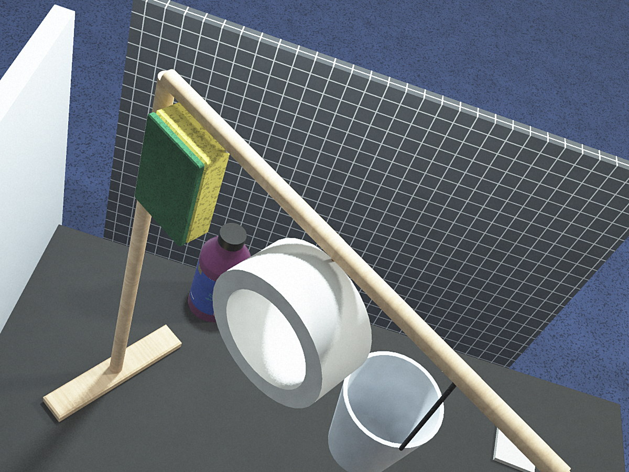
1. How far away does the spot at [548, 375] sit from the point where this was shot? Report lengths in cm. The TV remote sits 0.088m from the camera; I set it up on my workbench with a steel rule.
216 cm.
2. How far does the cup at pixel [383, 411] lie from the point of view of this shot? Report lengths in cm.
65.6 cm.
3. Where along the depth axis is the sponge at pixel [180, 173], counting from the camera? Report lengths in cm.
57.3 cm.
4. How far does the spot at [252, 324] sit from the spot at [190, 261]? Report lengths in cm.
90 cm.
